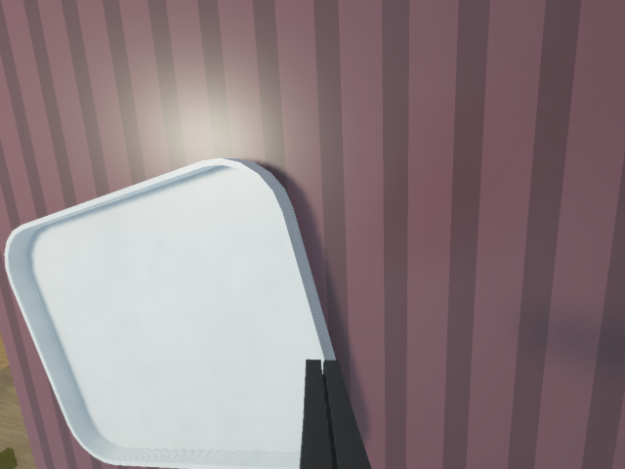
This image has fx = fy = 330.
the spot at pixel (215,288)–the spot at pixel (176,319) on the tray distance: 0.054 meters
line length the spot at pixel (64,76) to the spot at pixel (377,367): 0.347 meters
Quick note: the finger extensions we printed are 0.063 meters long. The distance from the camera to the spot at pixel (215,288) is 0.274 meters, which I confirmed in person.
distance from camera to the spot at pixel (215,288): 0.274 meters
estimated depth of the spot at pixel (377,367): 0.247 meters
